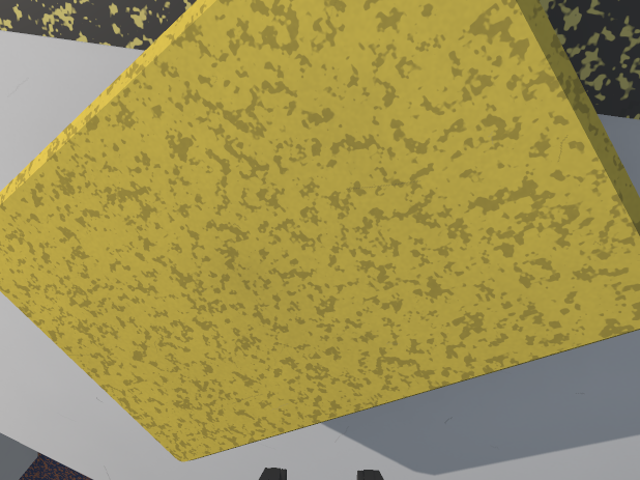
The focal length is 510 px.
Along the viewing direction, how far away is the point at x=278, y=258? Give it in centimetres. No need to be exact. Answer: 8
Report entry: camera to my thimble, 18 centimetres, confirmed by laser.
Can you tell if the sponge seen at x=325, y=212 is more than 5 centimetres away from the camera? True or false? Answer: True
